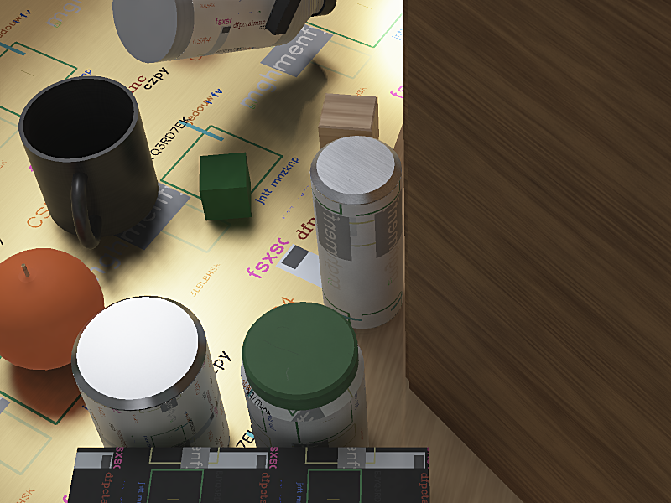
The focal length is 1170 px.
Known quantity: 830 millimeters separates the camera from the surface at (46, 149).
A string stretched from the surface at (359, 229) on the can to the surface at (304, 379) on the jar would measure 109 millimeters.
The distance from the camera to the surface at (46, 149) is 830 millimeters.
